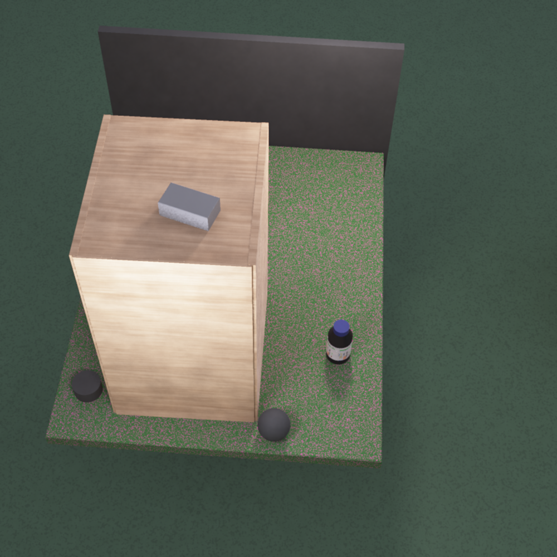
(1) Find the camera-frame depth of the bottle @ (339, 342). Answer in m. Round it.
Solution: ~1.7 m.
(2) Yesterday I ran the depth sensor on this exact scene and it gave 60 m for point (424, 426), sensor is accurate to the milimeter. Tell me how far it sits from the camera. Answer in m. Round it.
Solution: I think there's been a mix-up: it looks like 2.7 m, not 60 m.
